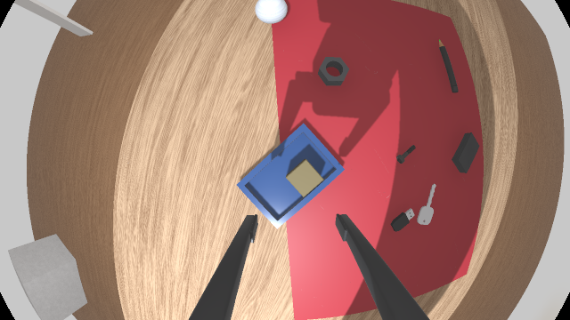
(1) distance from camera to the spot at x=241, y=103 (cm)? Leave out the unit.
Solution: 23.2
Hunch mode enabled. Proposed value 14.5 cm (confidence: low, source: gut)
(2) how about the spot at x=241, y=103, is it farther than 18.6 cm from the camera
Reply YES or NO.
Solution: YES
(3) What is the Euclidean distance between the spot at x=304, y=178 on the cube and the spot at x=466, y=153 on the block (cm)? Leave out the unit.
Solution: 25.1
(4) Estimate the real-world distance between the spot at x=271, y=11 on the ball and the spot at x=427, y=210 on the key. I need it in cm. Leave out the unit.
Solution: 33.7
